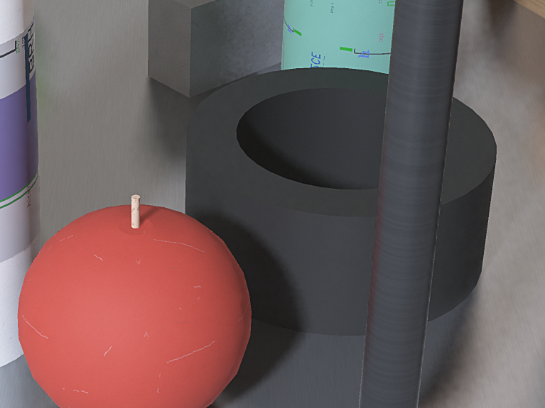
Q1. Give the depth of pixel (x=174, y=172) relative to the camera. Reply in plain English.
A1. The camera sees pixel (x=174, y=172) at a depth of 64.8 centimetres.

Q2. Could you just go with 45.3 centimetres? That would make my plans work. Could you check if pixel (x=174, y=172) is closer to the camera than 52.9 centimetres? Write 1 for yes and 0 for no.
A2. 0

